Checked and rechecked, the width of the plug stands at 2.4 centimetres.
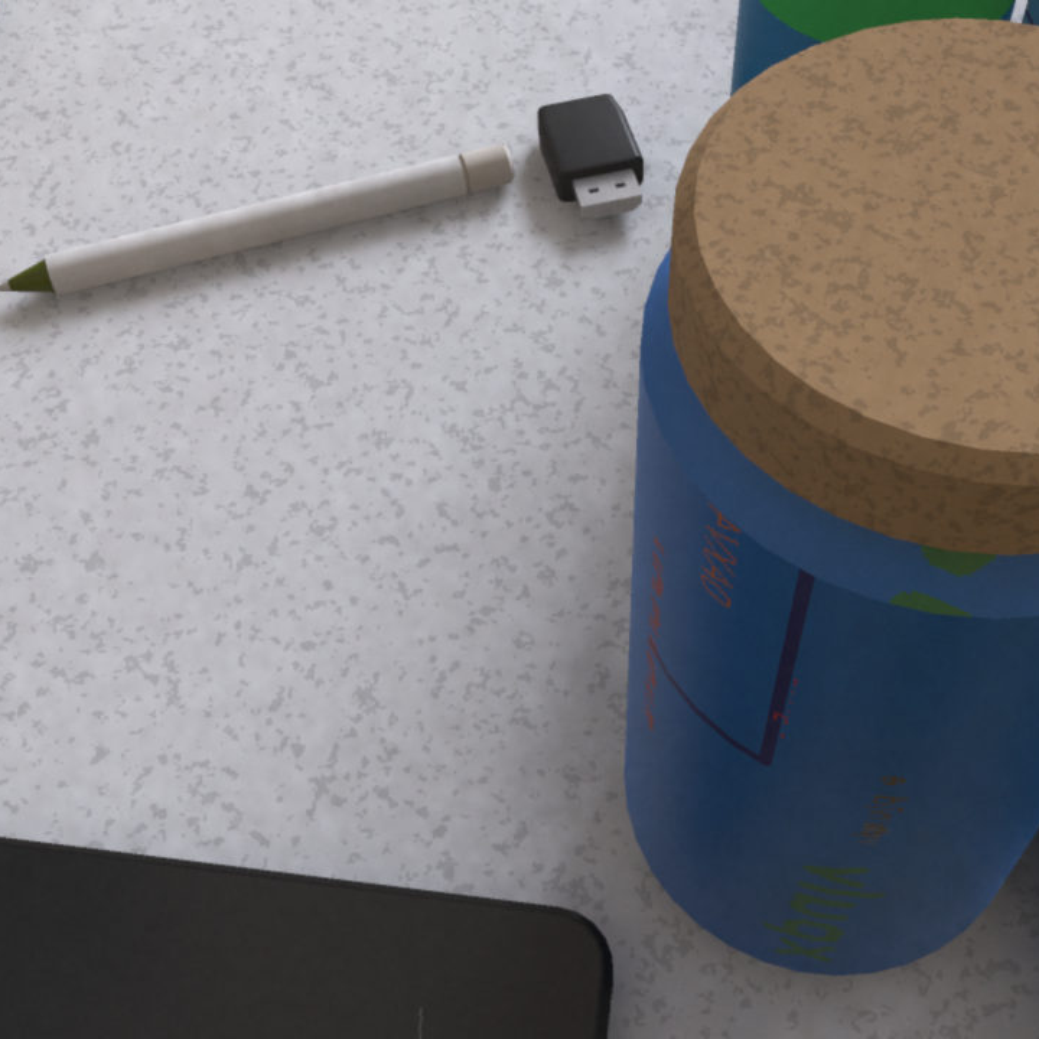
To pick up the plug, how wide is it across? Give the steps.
Real span = 2.4 cm (given)
No estimate is needed, so the answer is 2.4 cm.
